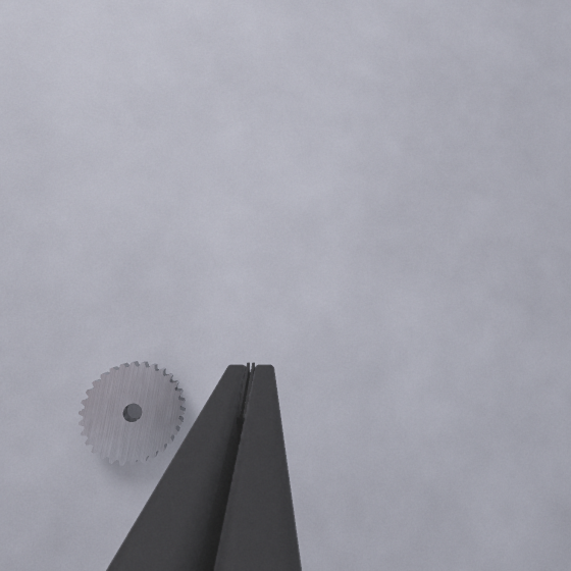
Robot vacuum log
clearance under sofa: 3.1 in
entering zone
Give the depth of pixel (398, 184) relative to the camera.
Around 8.9 in.

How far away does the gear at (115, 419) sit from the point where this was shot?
About 6.7 in.

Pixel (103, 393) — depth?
Somewhere near 6.7 in.

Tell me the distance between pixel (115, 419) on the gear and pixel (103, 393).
Estimated: 0.6 in.

